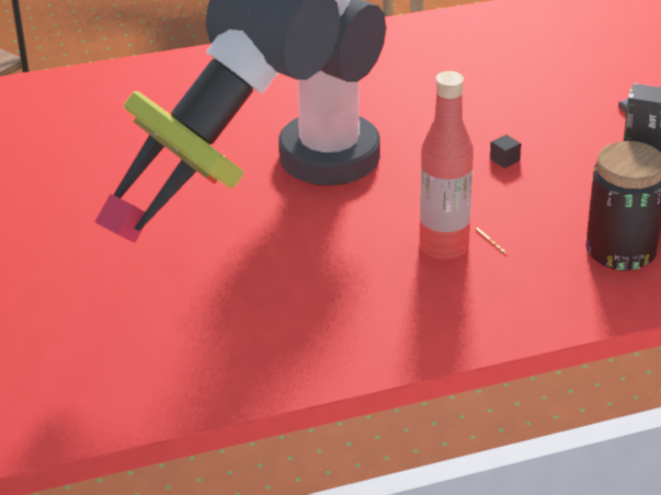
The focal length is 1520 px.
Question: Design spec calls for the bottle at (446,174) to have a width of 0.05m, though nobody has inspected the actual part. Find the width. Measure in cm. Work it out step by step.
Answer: Depth: about 172.7 cm
Edges: (420, 164), (473, 166)
Span in the image = sqrt((473 - 420)^2 + (166 - 164)^2) = 53 px
Physical span = depth * span in the image / focal length = 172.7 * 53 / 1520 = 6.0 cm
